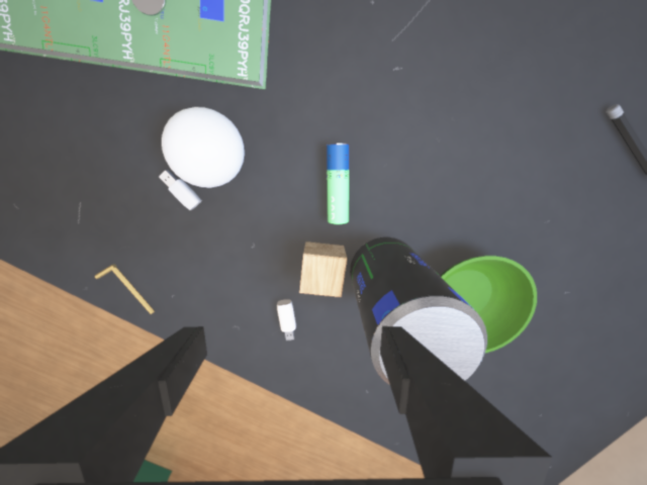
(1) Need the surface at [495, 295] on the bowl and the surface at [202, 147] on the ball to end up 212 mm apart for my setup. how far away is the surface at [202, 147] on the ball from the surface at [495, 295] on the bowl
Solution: 292 mm.
